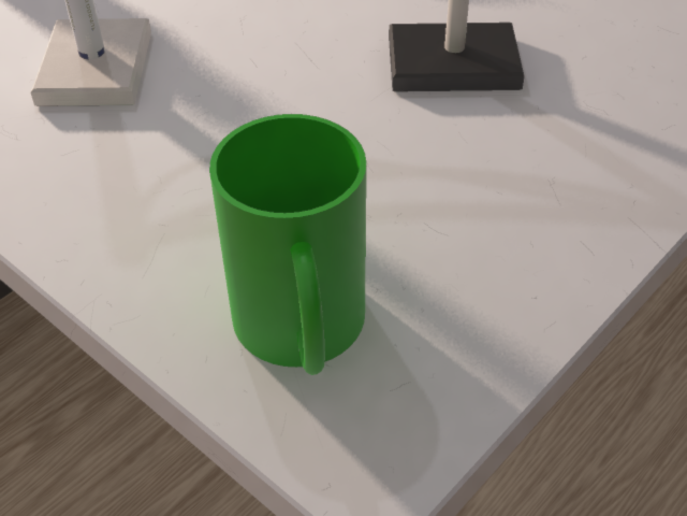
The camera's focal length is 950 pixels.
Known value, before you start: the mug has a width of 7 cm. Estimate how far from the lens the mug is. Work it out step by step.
True size = 7.0 cm (given)
Endpoints: (220, 244), (365, 244)
Size in pixels = 365 - 220 = 145 px
Distance = focal length * true size / size in pixels = 950 * 7.0 / 145 = 45.9 cm
